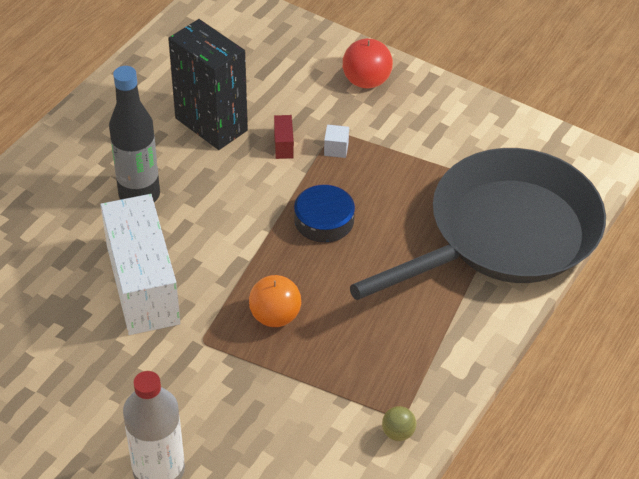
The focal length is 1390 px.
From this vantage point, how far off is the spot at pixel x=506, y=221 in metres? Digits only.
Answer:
2
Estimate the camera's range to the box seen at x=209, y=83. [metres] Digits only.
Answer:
2
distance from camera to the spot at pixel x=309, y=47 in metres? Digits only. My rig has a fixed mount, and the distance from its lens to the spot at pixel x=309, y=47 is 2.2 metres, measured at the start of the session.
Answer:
2.2
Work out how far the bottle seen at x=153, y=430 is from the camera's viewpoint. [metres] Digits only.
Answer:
1.6
